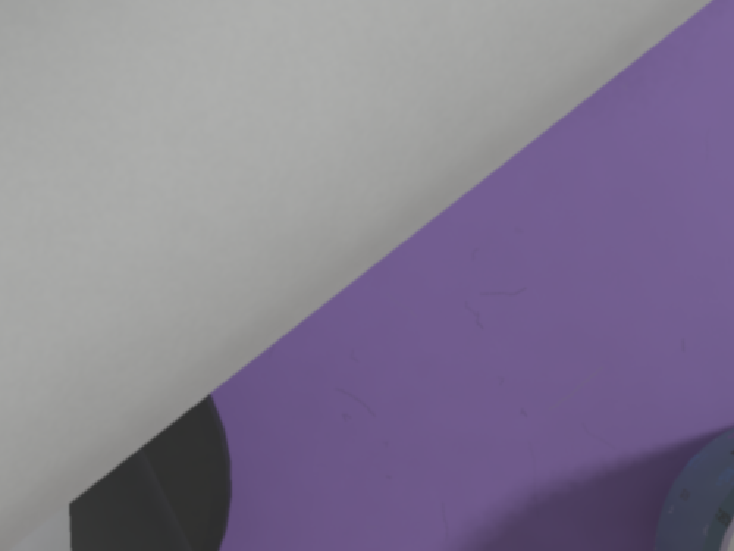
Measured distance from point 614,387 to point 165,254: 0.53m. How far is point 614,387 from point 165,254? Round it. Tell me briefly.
0.53m
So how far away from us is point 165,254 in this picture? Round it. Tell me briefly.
0.25m from the camera.
